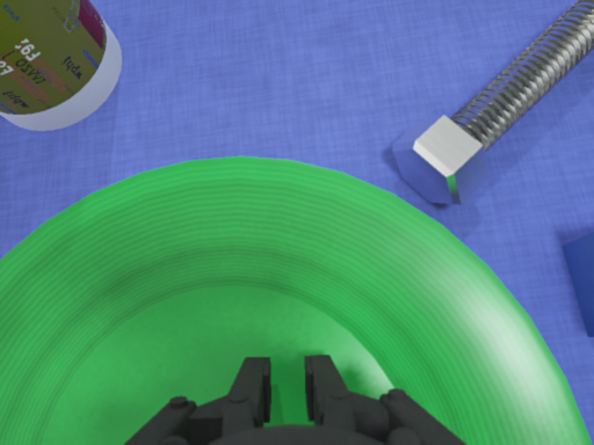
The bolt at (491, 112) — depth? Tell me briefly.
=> Roughly 163 mm.
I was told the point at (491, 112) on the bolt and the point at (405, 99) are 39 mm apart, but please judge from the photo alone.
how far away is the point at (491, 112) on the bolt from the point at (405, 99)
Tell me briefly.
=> roughly 42 mm
